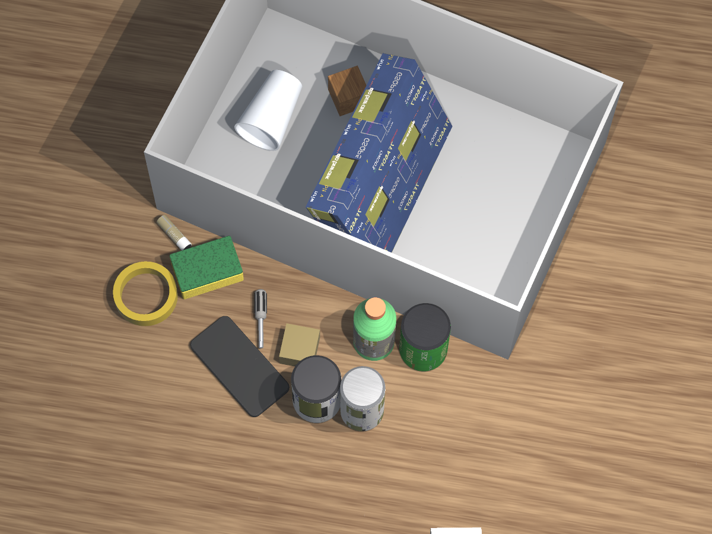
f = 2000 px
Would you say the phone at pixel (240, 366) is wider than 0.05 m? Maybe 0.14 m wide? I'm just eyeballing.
Yes
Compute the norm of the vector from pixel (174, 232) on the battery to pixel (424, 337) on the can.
Around 0.44 m, point to point.
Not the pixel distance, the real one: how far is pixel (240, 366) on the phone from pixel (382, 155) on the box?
Estimated: 0.39 m.
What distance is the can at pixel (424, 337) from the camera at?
Its depth is about 2.96 m.
